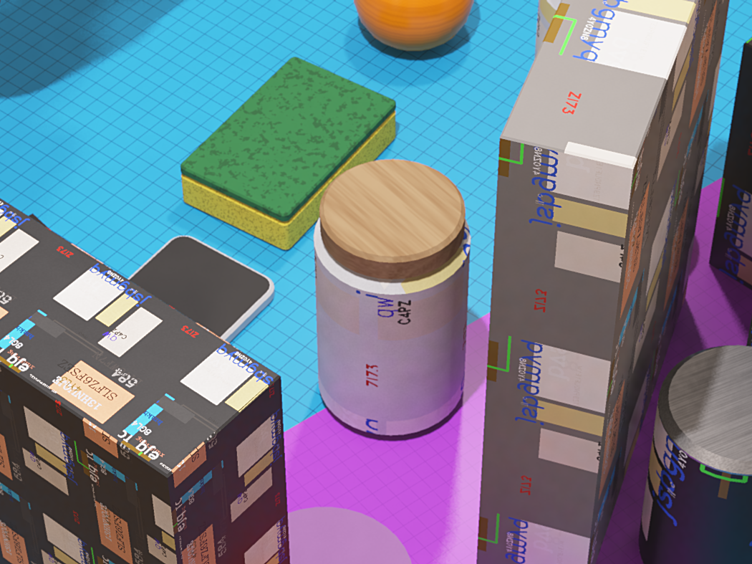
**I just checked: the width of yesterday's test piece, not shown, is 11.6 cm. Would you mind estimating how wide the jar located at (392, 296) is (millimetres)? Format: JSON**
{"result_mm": 72}

